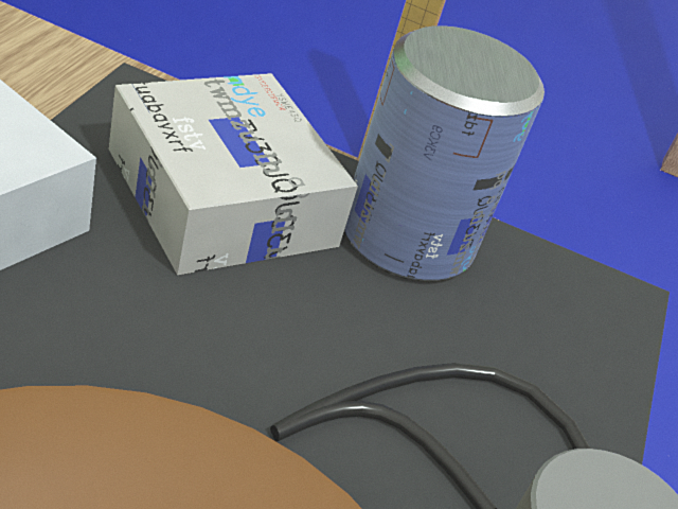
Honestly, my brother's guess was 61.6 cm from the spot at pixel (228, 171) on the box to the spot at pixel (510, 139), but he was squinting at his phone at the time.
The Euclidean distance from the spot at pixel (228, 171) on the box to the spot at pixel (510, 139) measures 13.3 cm.
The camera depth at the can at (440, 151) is 45.7 cm.
